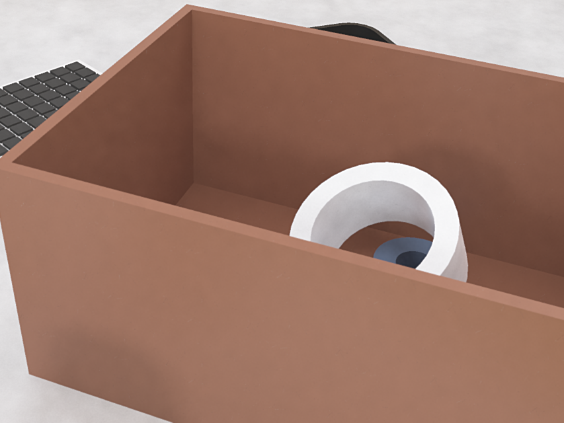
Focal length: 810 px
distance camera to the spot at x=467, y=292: 38.9 cm.
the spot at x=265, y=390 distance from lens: 47.8 cm.
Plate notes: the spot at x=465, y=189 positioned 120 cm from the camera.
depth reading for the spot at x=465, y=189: 120 cm.
